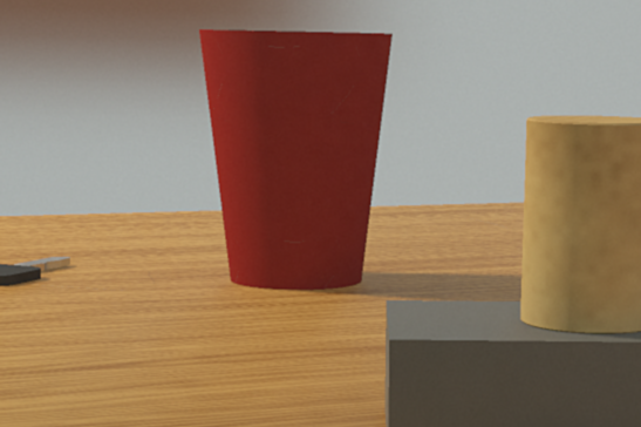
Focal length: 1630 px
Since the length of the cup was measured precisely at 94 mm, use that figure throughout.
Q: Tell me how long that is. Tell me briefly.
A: 94 mm end to end.
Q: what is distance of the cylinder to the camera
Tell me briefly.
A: The camera is 371 mm from the cylinder.
